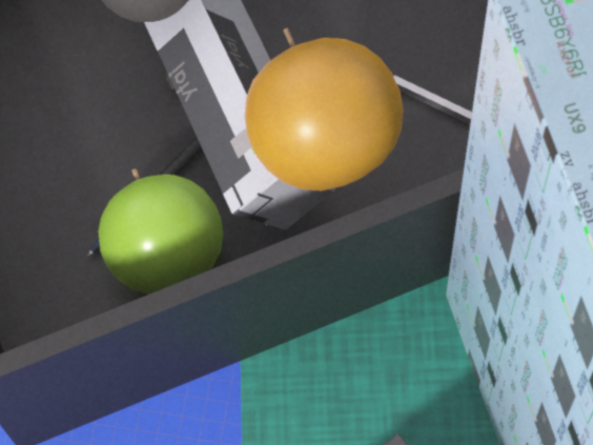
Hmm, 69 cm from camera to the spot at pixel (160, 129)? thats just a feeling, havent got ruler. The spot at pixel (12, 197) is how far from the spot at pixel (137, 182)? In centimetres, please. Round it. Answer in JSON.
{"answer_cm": 9}

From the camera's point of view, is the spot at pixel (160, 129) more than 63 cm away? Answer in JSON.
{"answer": true}

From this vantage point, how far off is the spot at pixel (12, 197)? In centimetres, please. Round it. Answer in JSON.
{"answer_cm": 94}

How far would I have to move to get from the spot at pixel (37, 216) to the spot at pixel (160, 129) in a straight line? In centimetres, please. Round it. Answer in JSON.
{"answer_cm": 8}

